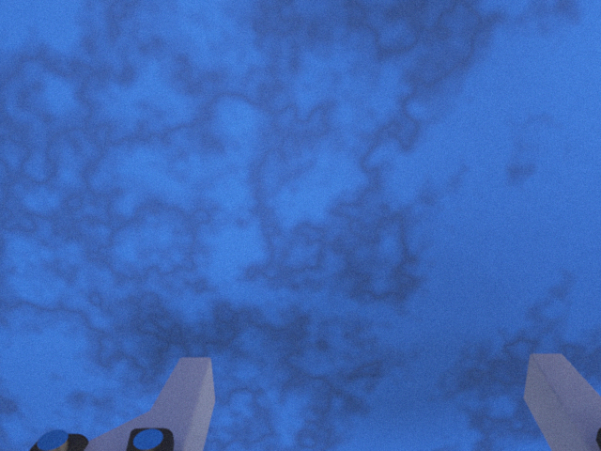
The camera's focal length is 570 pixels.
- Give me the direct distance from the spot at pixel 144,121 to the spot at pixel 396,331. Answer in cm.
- Going straight from the spot at pixel 144,121 to the spot at pixel 396,331 covers 7.2 cm.
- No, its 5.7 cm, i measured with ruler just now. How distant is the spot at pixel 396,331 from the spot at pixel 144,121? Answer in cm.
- The Euclidean distance from the spot at pixel 144,121 to the spot at pixel 396,331 measures 5.7 cm.
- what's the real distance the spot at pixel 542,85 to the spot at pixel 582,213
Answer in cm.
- The direct distance between the spot at pixel 542,85 and the spot at pixel 582,213 works out to 2.3 cm.
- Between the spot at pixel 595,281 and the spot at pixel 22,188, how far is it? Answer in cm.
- The distance from the spot at pixel 22,188 to the spot at pixel 595,281 is 9.9 cm.
